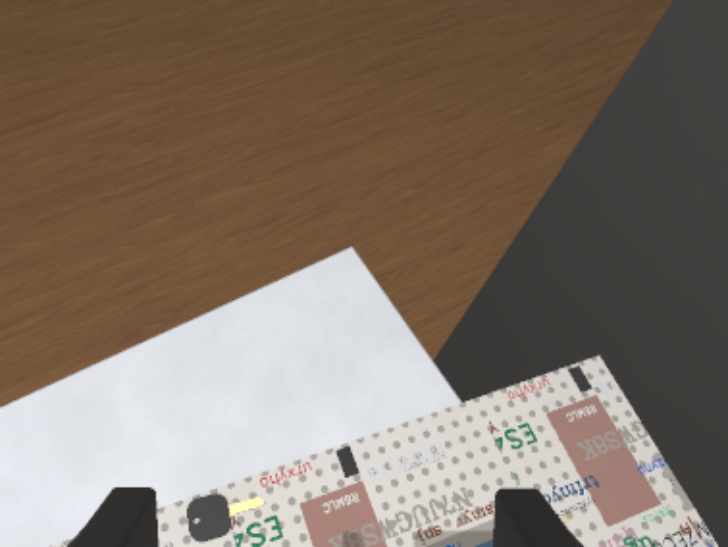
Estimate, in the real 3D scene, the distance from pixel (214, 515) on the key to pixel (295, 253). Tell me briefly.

Straight-line distance, pixel (214, 515) on the key to pixel (295, 253): 119.9cm.

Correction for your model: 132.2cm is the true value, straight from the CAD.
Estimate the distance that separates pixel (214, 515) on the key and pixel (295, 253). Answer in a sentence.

A straight line from pixel (214, 515) on the key to pixel (295, 253) would be 132.2cm long.

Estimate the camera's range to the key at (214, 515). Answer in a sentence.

Measured from the camera, the key at (214, 515) is 39cm away.

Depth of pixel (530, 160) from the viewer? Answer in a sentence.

Pixel (530, 160) is at a depth of 201.6cm.

